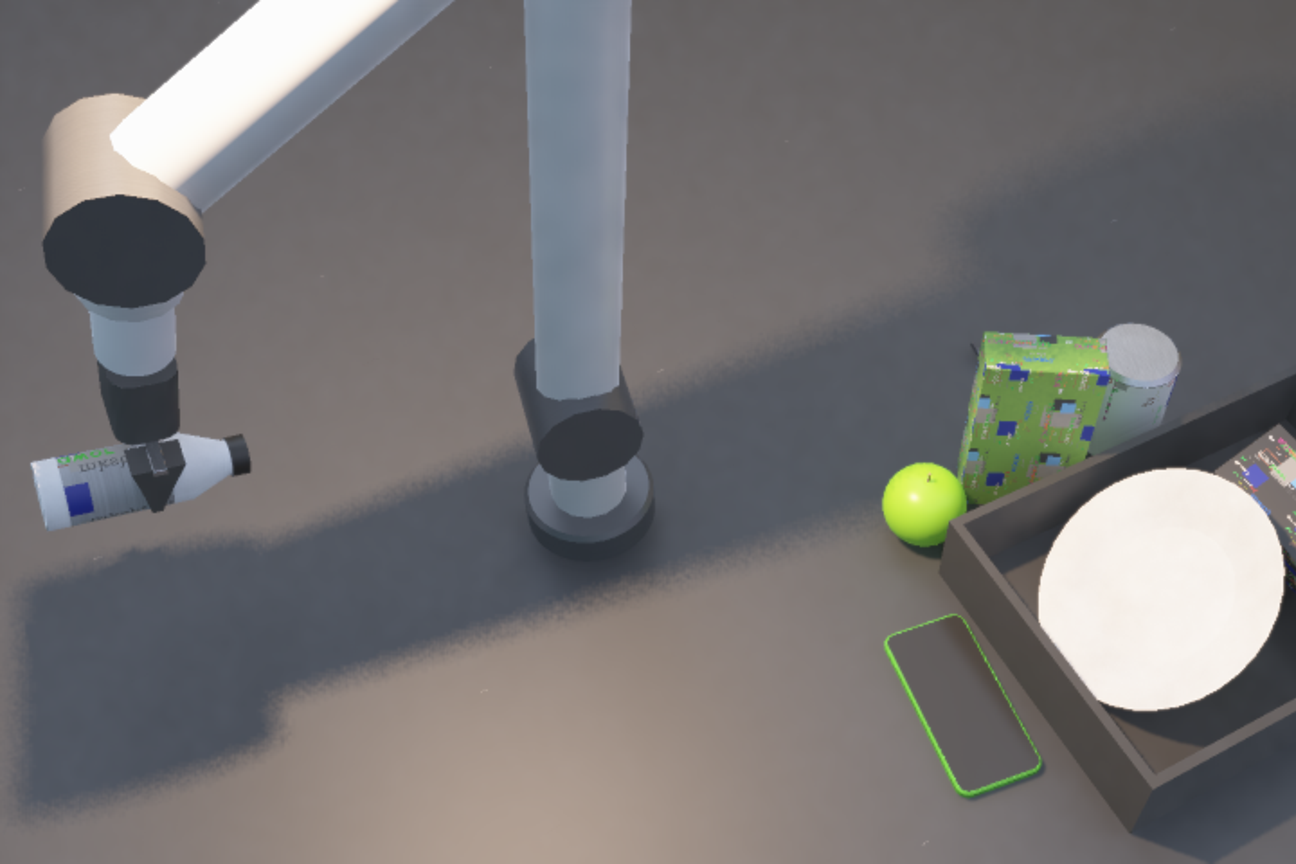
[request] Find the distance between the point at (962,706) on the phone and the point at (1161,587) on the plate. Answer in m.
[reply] 0.187 m
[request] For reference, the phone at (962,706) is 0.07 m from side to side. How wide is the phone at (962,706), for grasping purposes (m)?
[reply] 0.07 m
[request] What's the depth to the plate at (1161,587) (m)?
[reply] 1.121 m
